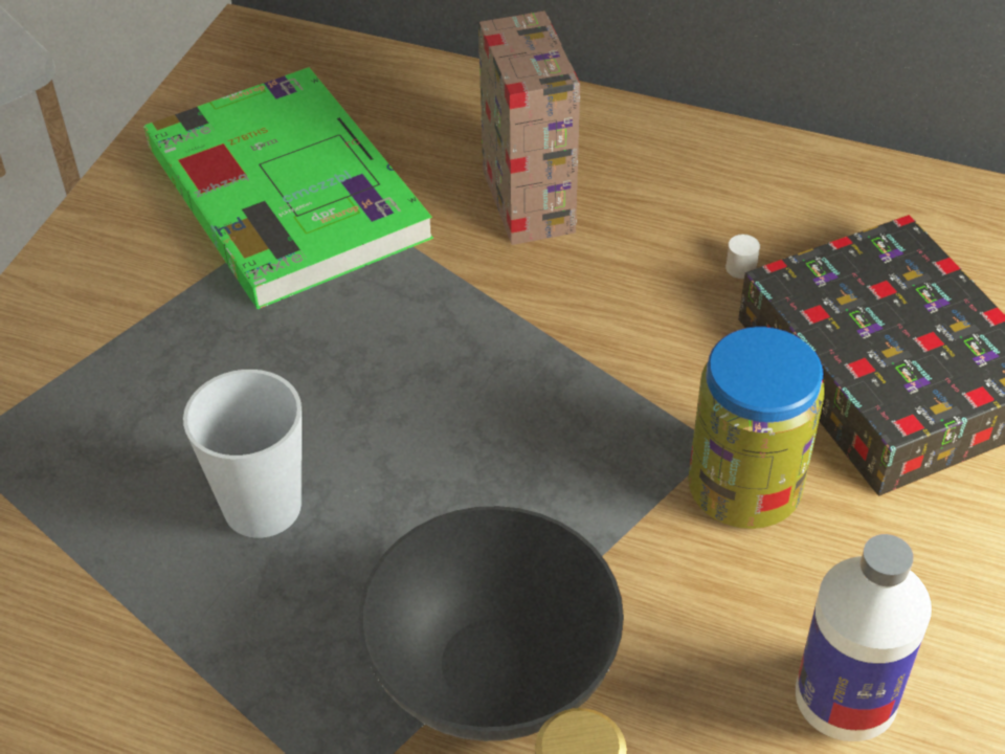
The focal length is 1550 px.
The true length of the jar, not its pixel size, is 0.15 m.
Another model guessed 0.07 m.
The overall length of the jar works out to 0.15 m.
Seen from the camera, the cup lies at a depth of 1.16 m.
